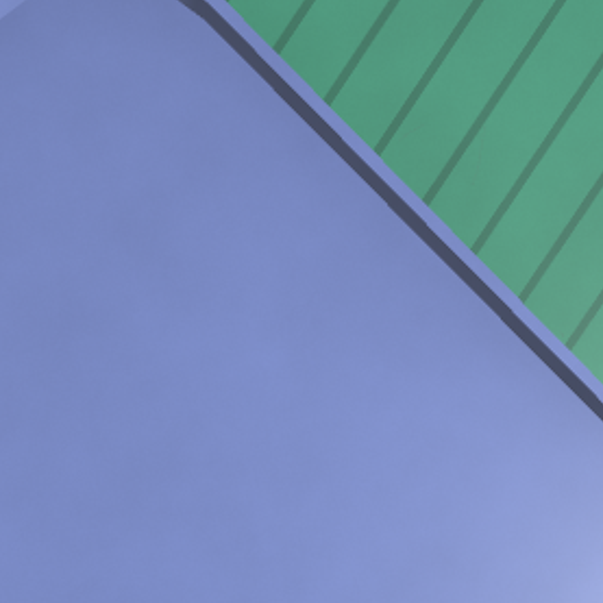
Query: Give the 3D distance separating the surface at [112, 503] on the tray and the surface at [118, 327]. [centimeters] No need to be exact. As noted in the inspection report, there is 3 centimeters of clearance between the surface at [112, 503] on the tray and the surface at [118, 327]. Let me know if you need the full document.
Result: 3 centimeters
